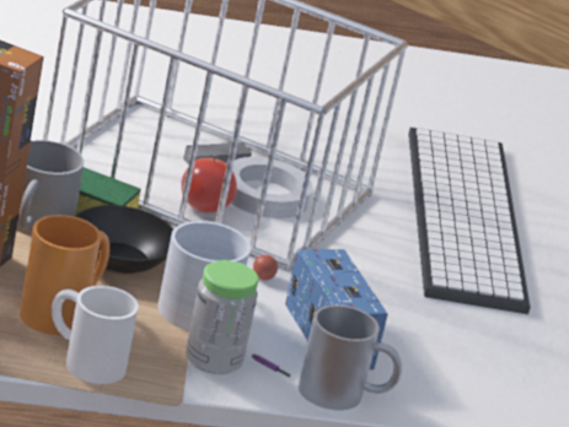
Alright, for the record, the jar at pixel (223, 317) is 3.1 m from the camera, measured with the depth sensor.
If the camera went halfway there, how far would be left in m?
1.55 m
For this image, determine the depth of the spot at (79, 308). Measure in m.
3.05 m
